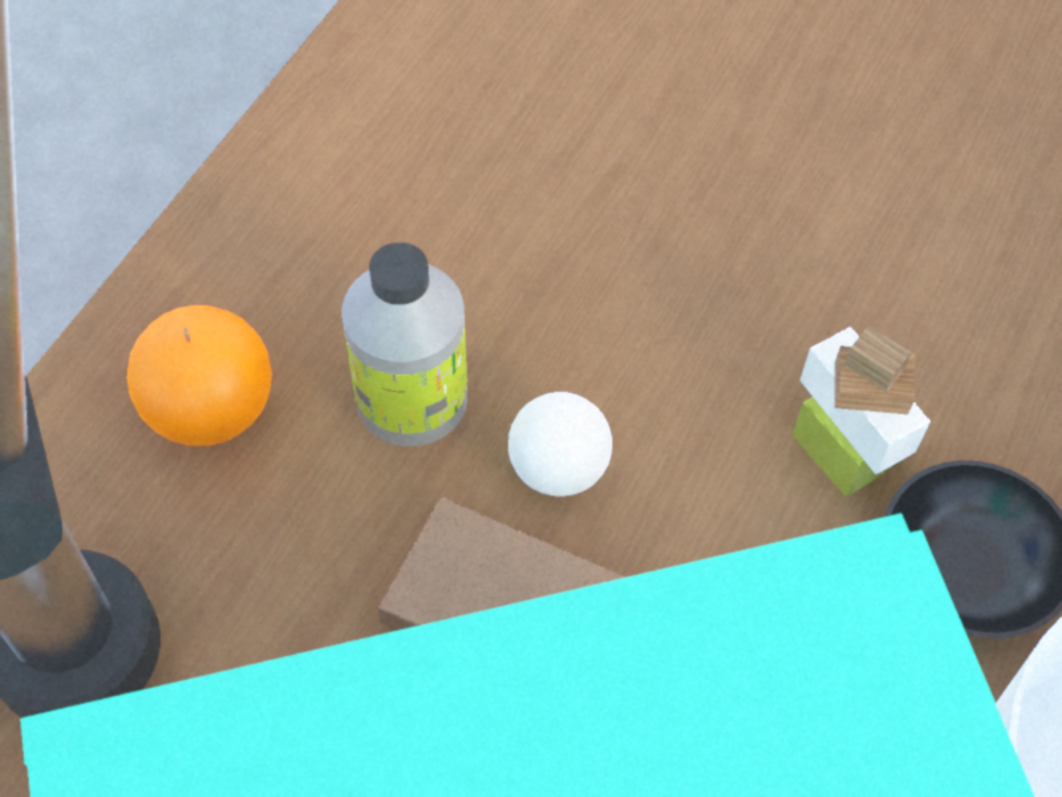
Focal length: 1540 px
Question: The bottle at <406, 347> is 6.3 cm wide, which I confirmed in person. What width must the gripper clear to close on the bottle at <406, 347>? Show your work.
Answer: Physical span = 6.3 cm (your figure)
Answer: 6.3 cm
